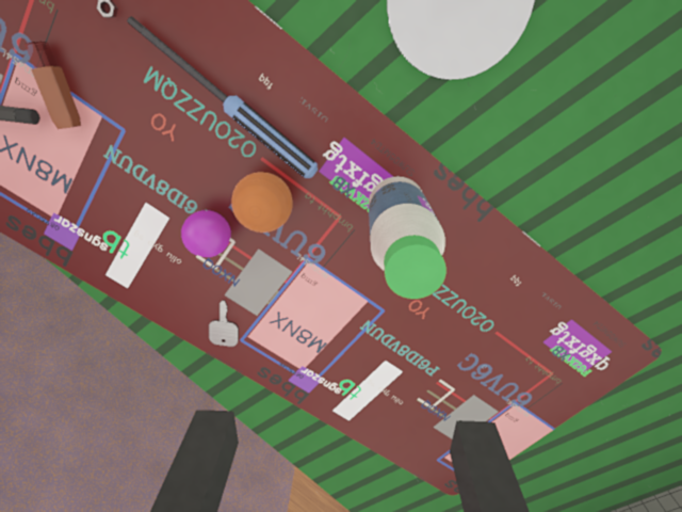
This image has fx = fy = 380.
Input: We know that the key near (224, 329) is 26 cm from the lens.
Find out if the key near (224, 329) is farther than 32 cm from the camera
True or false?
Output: False.
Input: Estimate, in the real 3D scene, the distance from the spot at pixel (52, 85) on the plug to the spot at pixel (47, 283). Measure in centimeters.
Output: 39.9
